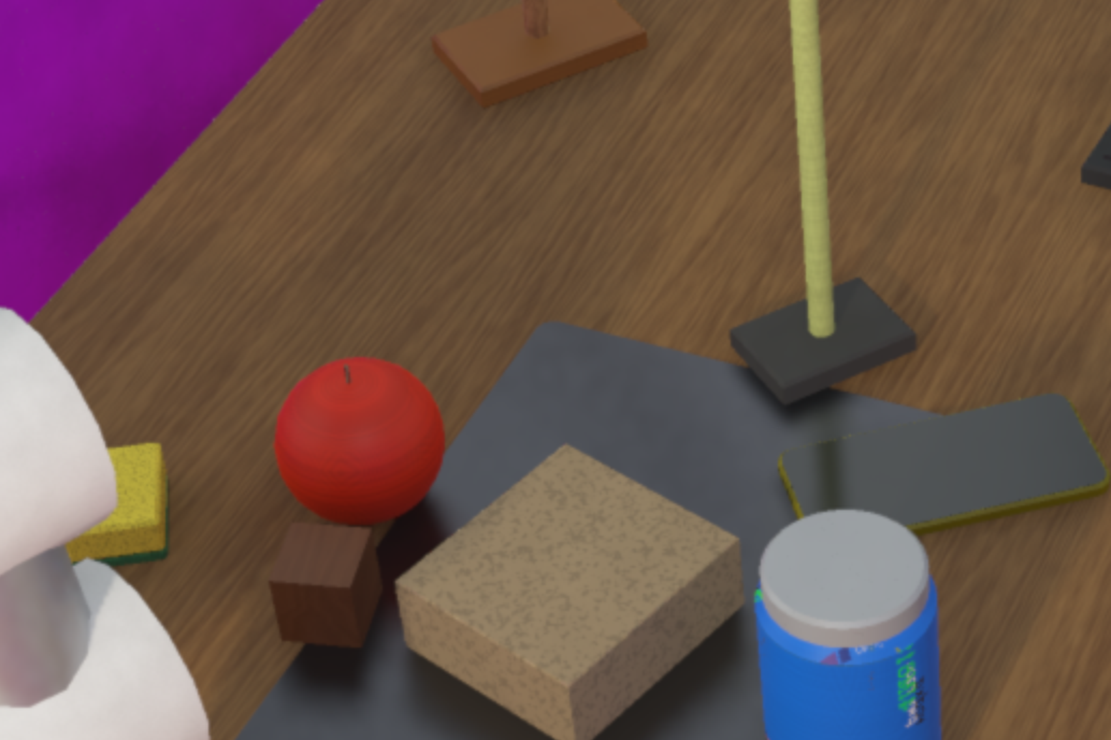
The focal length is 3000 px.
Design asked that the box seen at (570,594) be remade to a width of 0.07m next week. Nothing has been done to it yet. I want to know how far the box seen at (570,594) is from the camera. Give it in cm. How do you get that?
Real size ≈ 12.8 cm
Endpoints: (467, 683), (671, 502)
Size in pixels = sqrt((671 - 467)^2 + (683 - 502)^2) = 273 px
Distance = focal length * real size / size in pixels = 3000 * 12.8 / 273 = 140.7 cm
